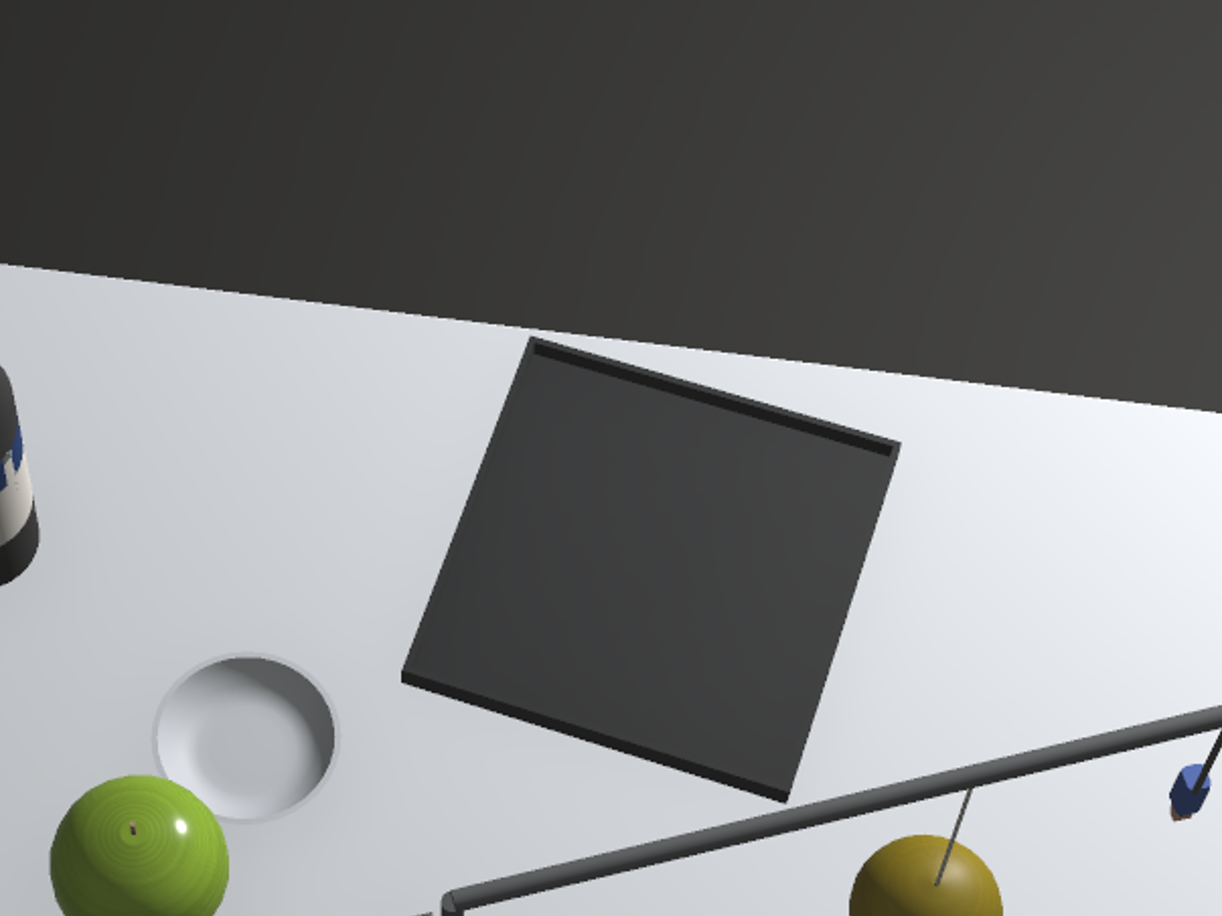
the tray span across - 0.6 feet
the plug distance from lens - 4.9 feet
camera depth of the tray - 5.7 feet
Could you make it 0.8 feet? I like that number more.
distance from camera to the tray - 5.7 feet
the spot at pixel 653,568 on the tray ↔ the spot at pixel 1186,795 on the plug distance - 1 foot
